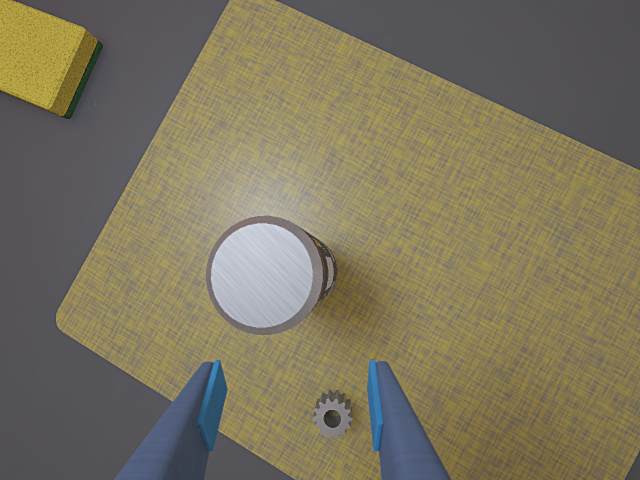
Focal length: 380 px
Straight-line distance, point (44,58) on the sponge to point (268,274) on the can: 297 millimeters.
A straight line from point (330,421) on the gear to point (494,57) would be 307 millimeters long.
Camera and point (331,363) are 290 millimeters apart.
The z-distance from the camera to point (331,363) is 290 millimeters.
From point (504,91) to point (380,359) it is 230 millimeters.
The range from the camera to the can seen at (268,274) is 163 millimeters.
